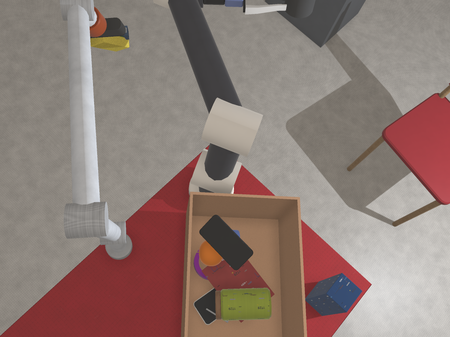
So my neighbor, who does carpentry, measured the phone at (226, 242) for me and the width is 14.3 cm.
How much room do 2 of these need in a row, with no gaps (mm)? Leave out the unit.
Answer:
286
